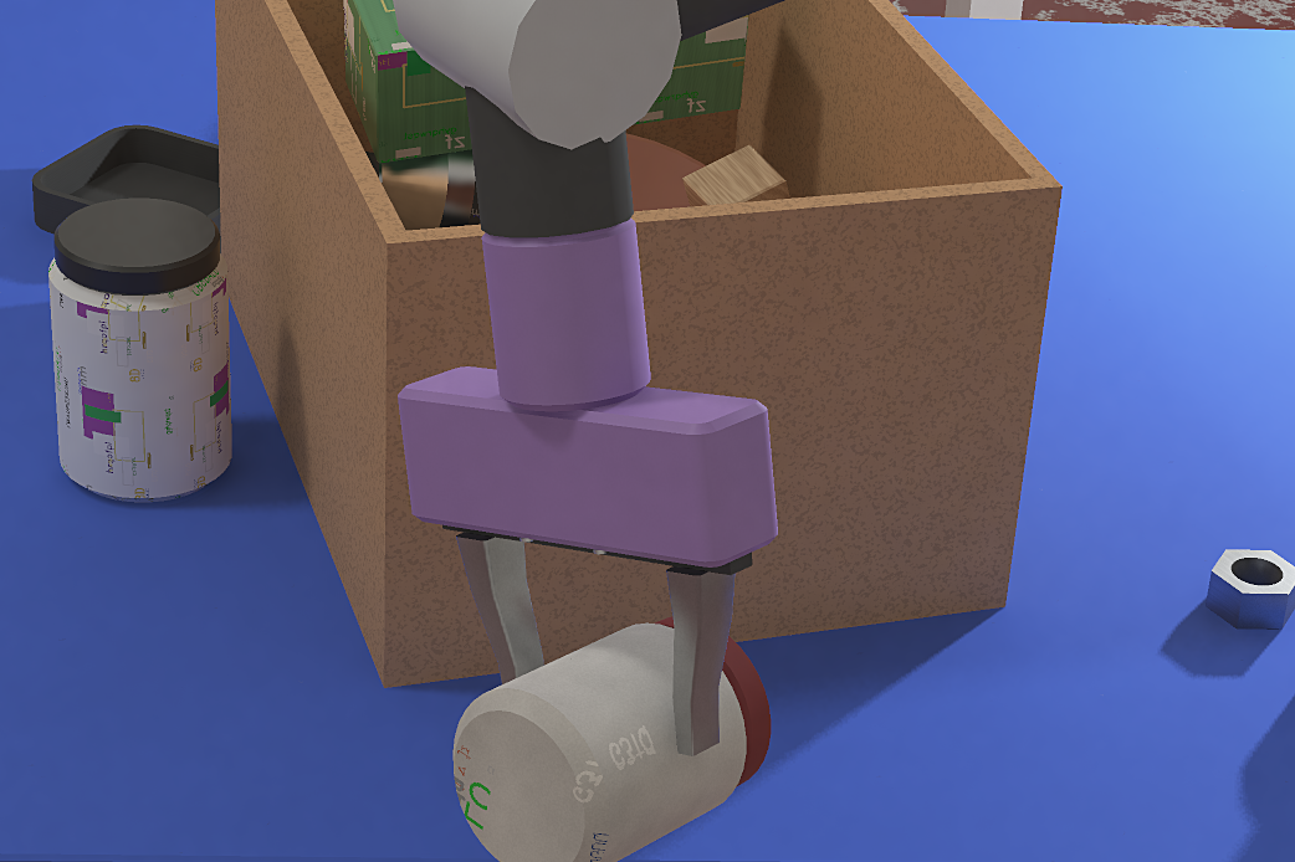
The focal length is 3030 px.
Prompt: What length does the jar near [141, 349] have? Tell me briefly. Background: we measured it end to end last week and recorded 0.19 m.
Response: It's 0.19 m long.

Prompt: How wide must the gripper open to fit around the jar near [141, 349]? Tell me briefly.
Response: 0.11 m wide.

